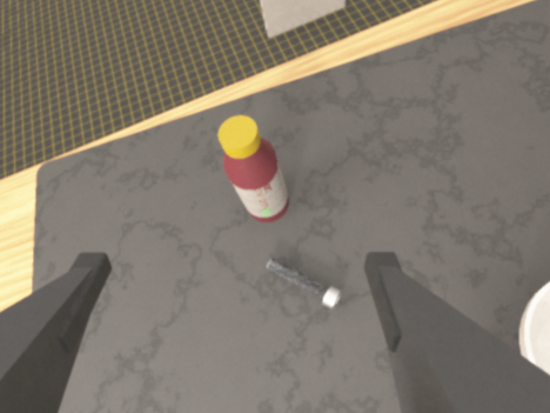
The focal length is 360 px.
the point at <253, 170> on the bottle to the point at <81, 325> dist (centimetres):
19.8
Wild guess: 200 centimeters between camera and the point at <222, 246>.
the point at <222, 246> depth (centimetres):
37
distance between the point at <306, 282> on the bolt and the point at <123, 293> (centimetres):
19.1
